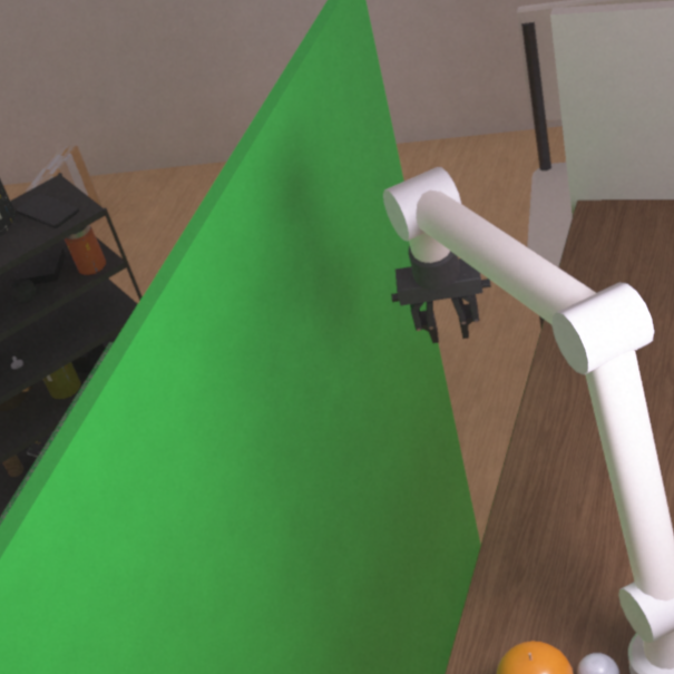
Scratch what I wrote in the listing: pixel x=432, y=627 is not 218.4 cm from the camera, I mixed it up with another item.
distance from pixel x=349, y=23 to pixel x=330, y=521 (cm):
71.6
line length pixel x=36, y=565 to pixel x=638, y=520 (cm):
55.1
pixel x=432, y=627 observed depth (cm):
231.3
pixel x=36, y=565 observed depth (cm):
110.7
